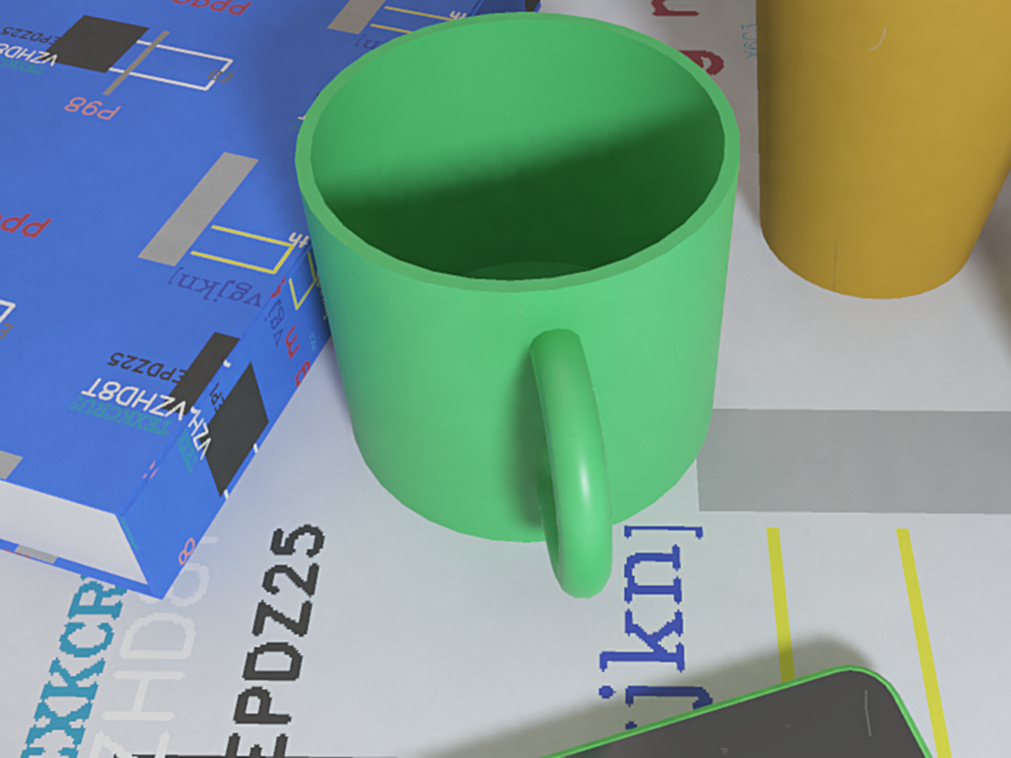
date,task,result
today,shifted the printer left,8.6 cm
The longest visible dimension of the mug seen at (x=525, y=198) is 11.8 cm.
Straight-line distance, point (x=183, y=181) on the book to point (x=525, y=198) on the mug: 8.6 cm.
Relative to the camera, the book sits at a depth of 32 cm.
